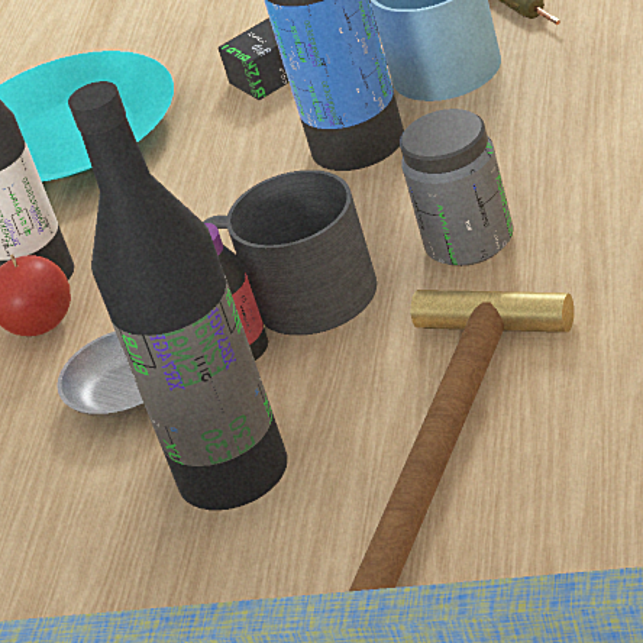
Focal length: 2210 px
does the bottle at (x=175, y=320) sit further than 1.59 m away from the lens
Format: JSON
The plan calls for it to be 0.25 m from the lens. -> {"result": false}
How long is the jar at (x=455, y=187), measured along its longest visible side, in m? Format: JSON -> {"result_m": 0.11}
